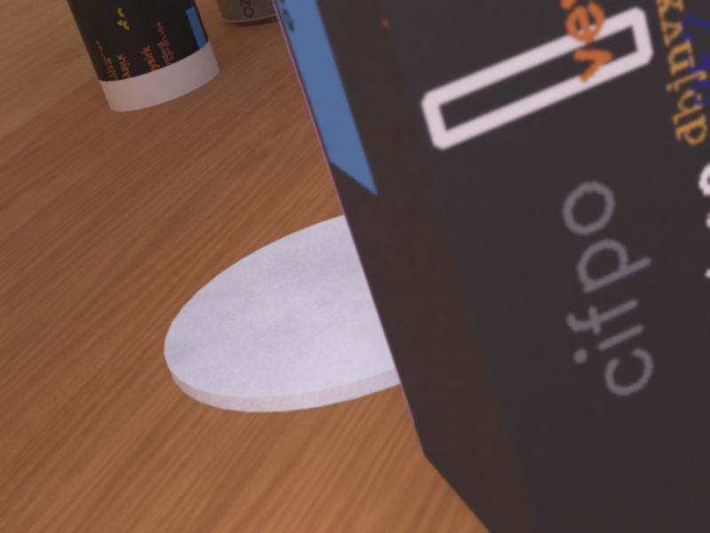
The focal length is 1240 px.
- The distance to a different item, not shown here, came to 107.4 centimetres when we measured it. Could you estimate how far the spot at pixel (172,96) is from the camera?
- Approx. 56.7 centimetres.
